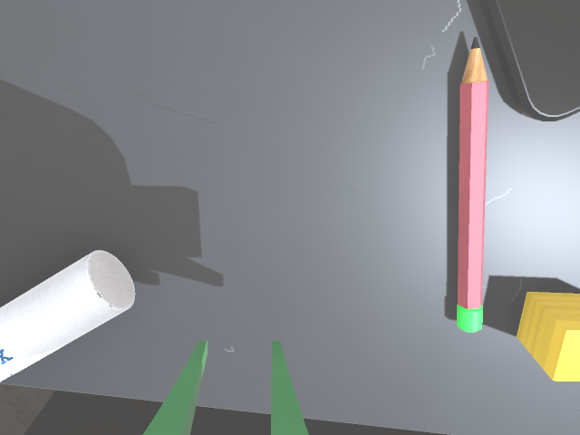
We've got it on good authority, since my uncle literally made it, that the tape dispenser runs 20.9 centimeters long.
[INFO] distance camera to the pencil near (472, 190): 13.6 centimeters
